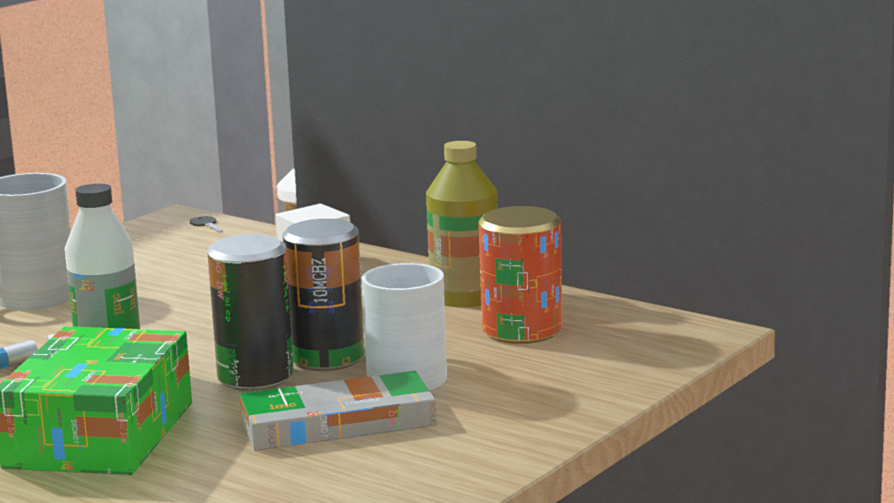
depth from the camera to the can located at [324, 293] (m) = 1.59
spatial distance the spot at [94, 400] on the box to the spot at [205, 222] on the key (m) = 0.65
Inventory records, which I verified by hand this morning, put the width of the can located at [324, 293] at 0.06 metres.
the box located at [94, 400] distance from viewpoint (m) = 1.35
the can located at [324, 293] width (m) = 0.06
